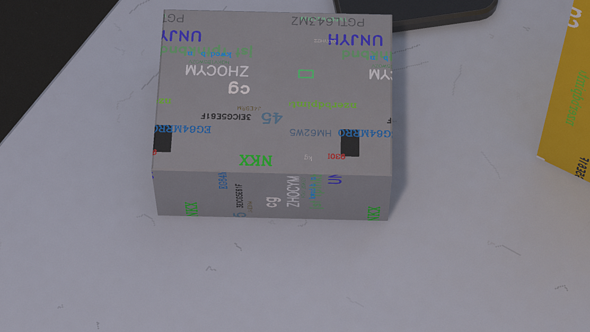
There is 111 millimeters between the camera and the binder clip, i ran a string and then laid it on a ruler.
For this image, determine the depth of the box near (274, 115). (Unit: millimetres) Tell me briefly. Maybe 762 millimeters.
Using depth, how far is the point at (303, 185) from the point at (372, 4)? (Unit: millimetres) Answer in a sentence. The distance is about 118 millimeters.
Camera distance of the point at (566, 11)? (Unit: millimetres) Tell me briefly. Approximately 841 millimeters.
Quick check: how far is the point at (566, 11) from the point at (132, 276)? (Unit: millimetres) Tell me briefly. Looks like 244 millimeters.
